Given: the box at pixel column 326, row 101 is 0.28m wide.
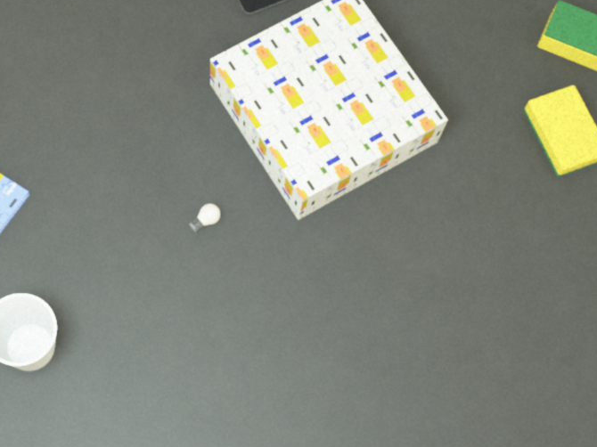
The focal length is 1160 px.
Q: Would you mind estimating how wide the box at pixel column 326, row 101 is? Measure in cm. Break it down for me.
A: Physical span ≈ 28.0 cm, as given
Answer: 28.0 cm
